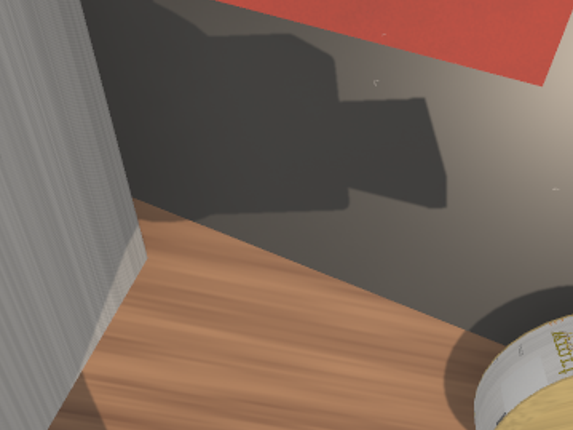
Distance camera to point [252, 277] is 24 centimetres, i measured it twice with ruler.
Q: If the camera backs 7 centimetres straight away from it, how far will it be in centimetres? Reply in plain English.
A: That would be 31 centimetres.
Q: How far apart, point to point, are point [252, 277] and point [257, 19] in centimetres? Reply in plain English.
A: Point [252, 277] and point [257, 19] are 9.3 centimetres apart.
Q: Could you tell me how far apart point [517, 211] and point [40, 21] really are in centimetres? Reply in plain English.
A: From point [517, 211] to point [40, 21] it is 15.1 centimetres.
